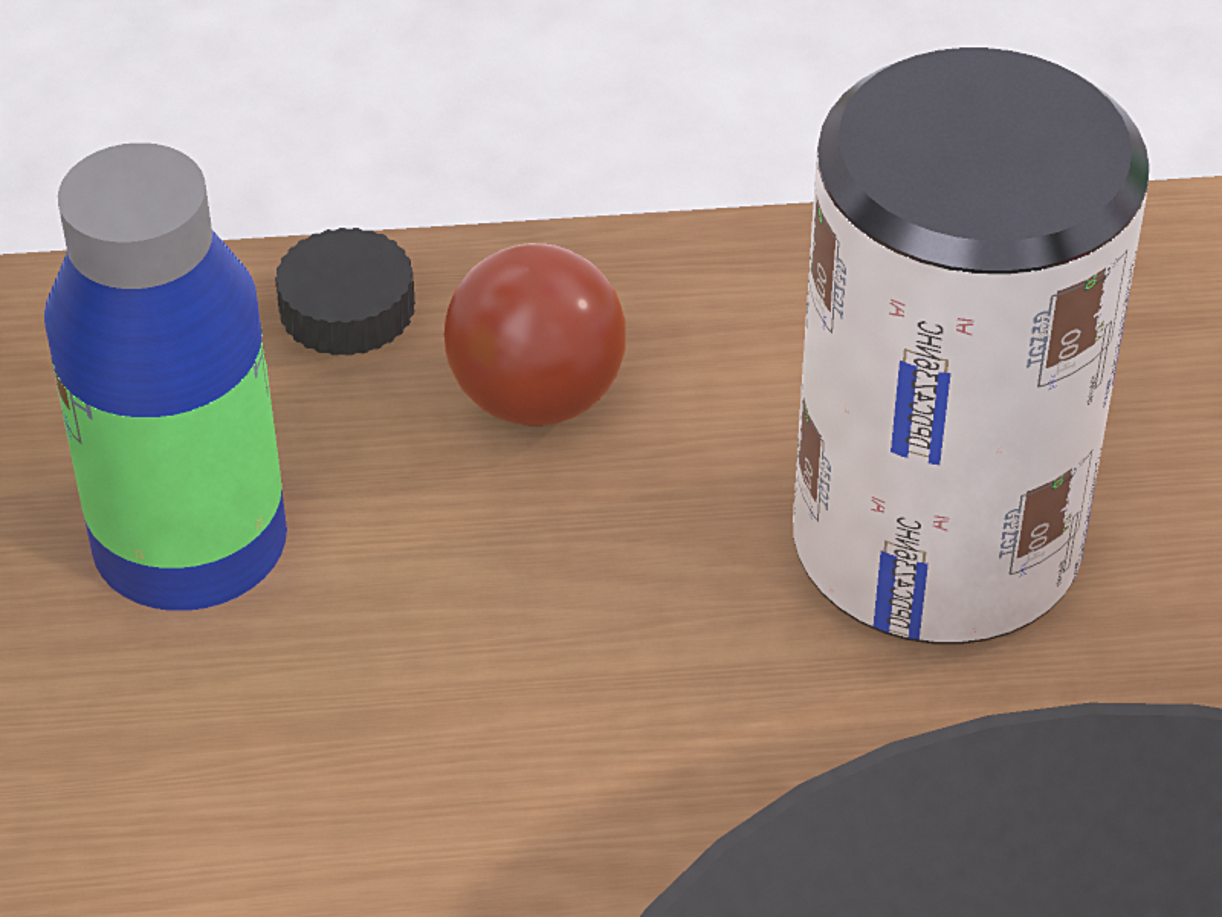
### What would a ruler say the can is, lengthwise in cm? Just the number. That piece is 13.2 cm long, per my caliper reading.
13.2

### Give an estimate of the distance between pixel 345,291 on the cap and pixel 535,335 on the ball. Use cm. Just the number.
6.7

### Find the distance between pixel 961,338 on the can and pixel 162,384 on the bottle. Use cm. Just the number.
16.4

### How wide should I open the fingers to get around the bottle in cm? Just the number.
4.4

